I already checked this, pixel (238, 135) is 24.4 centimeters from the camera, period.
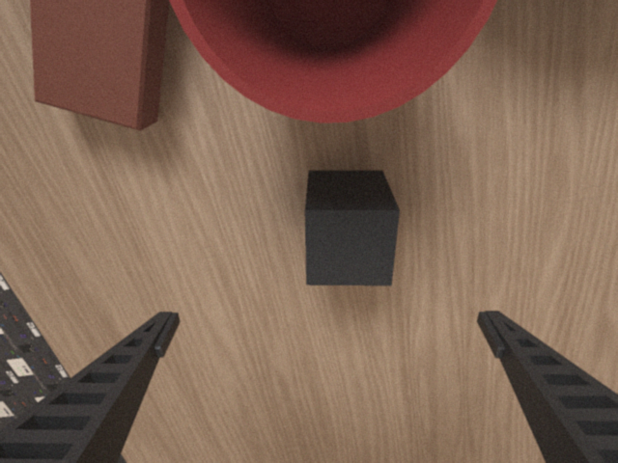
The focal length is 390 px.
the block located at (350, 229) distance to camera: 20.2 centimeters
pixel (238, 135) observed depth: 24.4 centimeters
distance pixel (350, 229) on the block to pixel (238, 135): 9.7 centimeters
